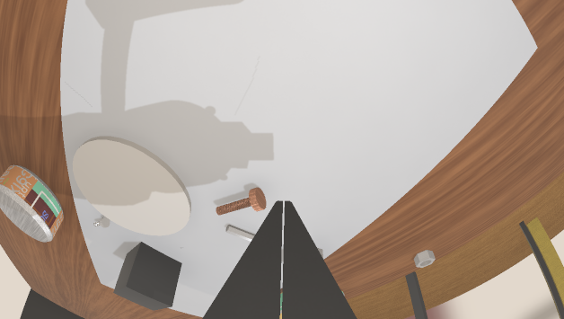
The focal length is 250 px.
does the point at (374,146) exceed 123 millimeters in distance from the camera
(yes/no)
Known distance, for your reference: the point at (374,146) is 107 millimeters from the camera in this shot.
No
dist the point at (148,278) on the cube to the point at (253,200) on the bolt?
113 millimeters
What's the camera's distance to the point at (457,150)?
108 millimeters
